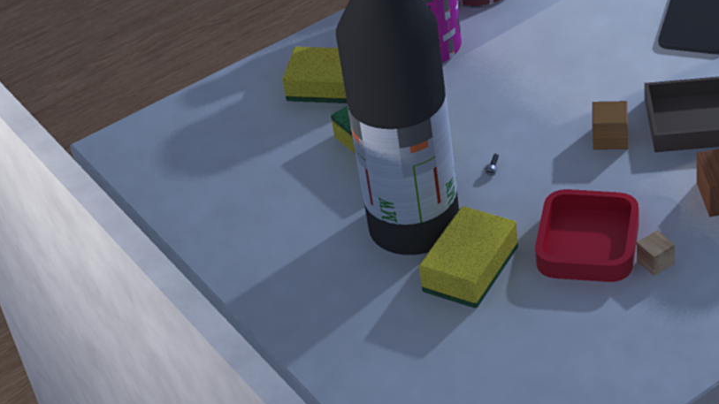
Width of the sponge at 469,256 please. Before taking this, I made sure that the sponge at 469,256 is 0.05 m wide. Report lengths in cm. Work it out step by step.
Real span = 5.0 cm, as given
So the width is 5.0 cm.
